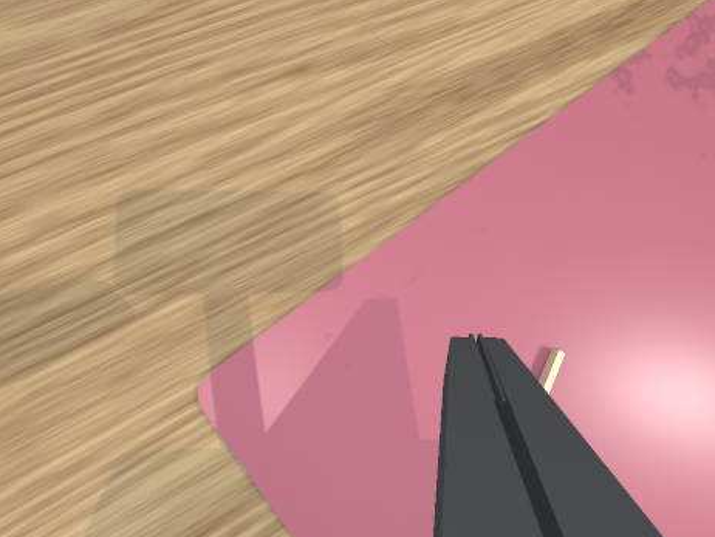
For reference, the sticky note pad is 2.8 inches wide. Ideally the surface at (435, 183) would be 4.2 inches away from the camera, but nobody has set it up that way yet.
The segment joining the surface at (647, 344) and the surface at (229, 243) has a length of 7.1 inches.
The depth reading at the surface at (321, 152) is 7.5 inches.
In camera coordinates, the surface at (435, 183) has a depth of 7.8 inches.
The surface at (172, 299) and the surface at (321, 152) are 3.2 inches apart.
